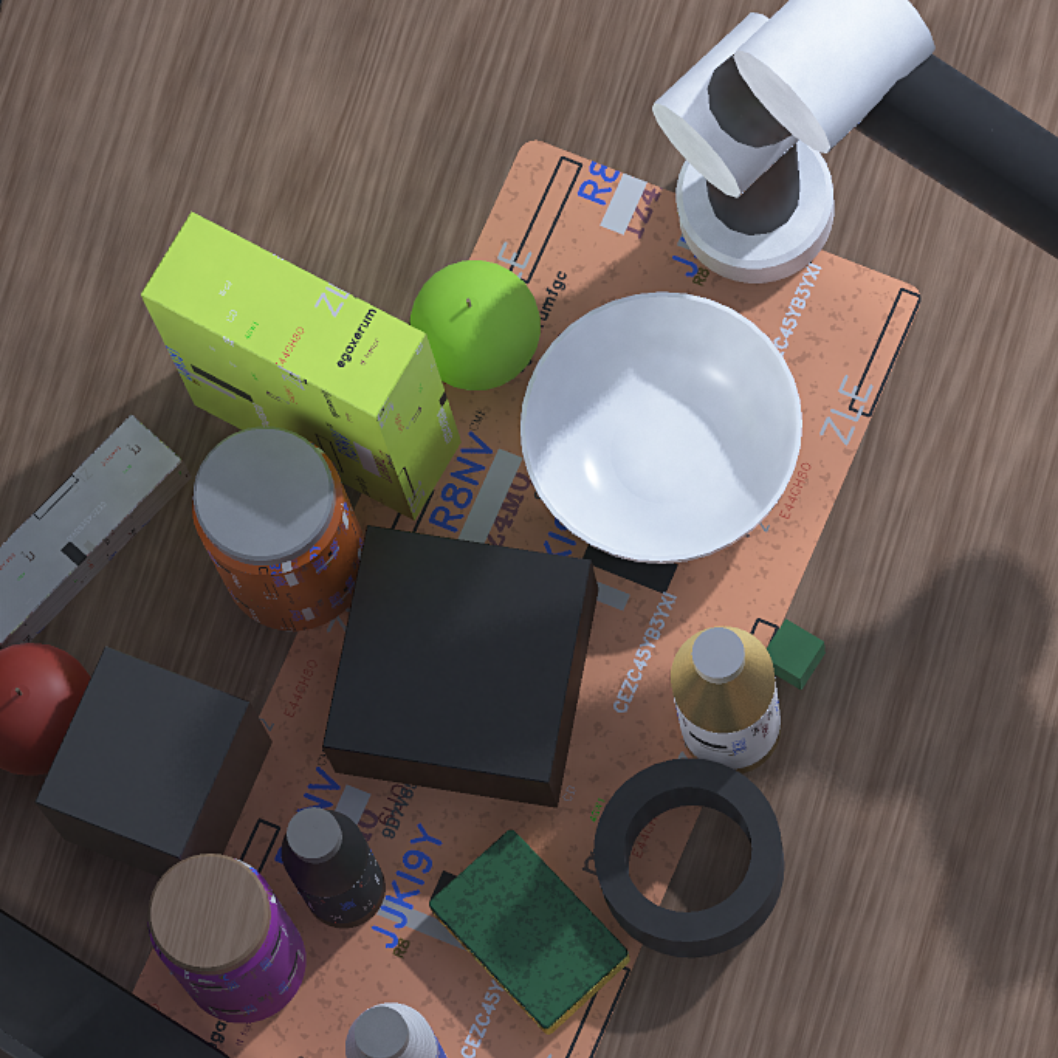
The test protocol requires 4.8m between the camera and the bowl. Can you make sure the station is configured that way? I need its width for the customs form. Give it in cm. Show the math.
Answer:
Distance from the camera ≈ 293.7 cm
Endpoints: (538, 366), (785, 489)
Apparent size = √((785 - 538)² + (489 - 366)²) = 276 px
Focal length ≈ 4830 px
Actual size = distance from the camera · apparent size / focal length = 293.7 · 276 / 4830 = 16.8 cm
